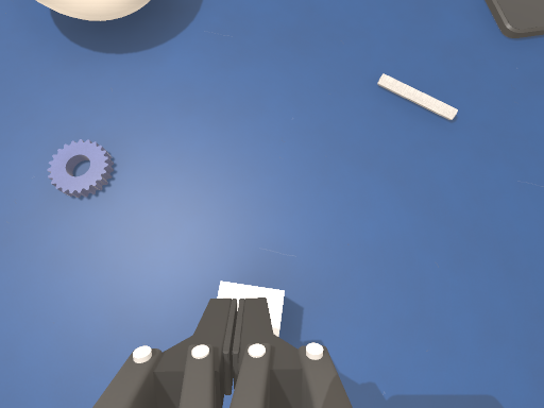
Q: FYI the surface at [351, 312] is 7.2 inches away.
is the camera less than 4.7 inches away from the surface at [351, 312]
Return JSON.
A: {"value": false}
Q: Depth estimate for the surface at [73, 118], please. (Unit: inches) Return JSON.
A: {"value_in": 8.7}
